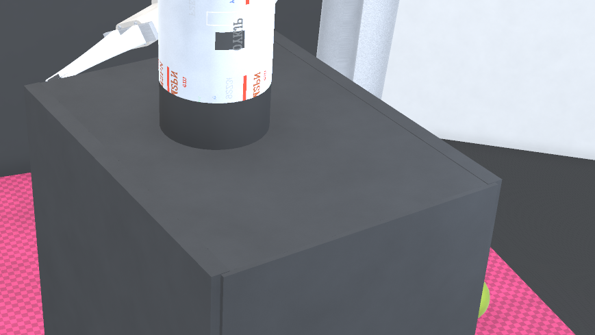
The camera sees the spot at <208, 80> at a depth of 0.818 m.
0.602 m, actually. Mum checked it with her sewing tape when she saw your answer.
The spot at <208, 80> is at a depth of 0.602 m.
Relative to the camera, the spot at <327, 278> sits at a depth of 0.562 m.
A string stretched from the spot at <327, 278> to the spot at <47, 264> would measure 0.247 m.
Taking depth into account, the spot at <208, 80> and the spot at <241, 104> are 0.024 m apart.
